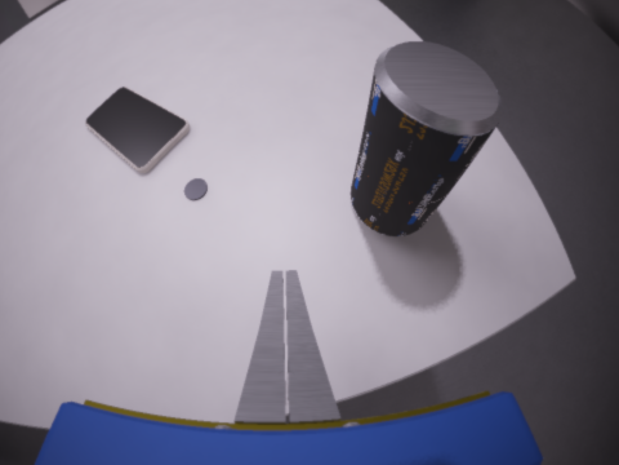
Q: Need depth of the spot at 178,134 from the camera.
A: 0.248 m
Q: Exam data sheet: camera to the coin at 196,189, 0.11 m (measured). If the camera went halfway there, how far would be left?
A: 0.055 m
